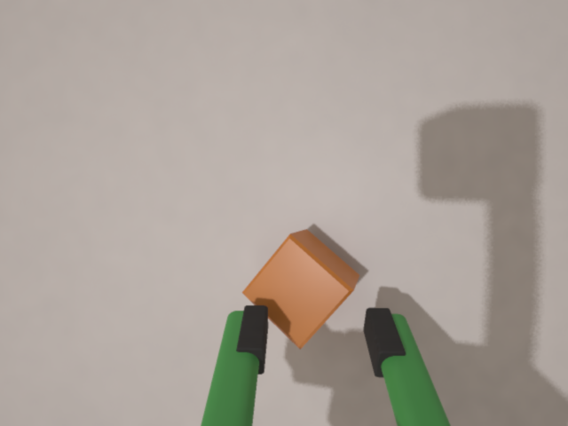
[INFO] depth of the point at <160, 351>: 18 cm
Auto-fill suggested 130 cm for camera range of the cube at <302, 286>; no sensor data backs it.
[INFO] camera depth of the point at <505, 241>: 14 cm
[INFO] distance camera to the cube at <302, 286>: 13 cm
